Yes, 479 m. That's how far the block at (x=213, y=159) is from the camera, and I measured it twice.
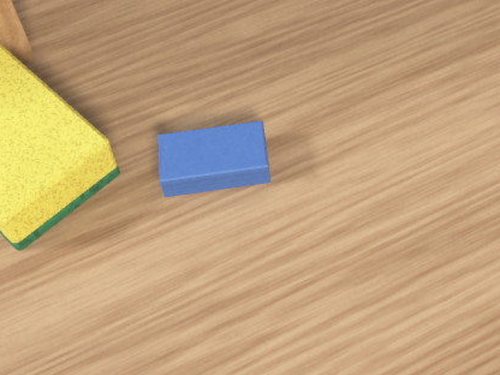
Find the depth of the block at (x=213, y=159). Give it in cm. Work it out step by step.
479 m can't be right, so I'll go by the picture.
Real size ≈ 3.1 cm
Opposite edges: (208, 127), (216, 189)
Size in pixels = √((216 - 208)² + (189 - 127)²) = 63 px
Focal length ≈ 990 px
Distance = focal length × real size / size in pixels = 990 × 3.1 / 63 = 48.7 cm
